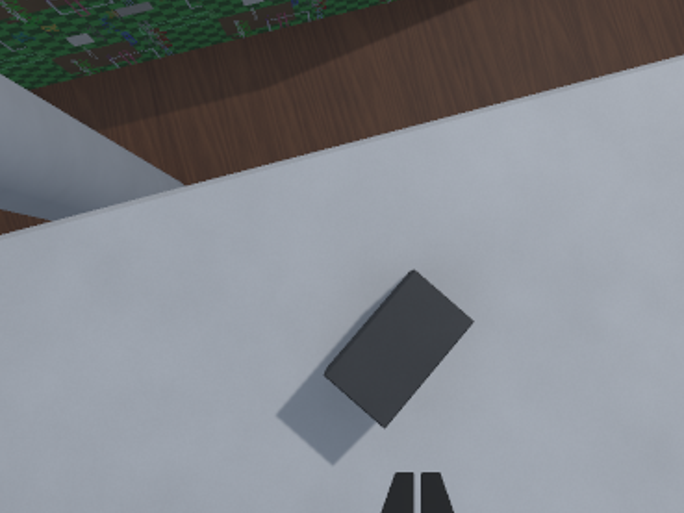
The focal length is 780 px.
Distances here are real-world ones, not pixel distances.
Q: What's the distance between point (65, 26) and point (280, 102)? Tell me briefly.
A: I'd say 29 cm.
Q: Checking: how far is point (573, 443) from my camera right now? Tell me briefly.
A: 25 cm.
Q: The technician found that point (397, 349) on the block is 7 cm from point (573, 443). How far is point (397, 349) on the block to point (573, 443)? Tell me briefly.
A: I get 7 cm.
